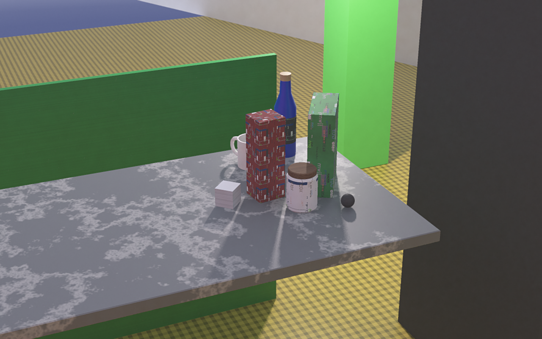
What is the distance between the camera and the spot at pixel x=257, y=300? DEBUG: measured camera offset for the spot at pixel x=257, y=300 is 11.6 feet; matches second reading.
Using the given value, 11.6 feet.

